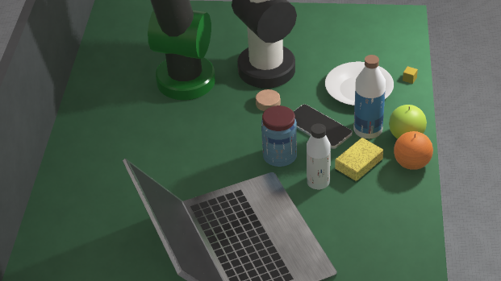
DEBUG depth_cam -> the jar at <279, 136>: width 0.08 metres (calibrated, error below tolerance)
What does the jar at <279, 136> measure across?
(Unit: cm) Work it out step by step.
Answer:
Physical span ≈ 8.0 cm (from the question)
There's nothing to calculate: the width is 8.0 cm.
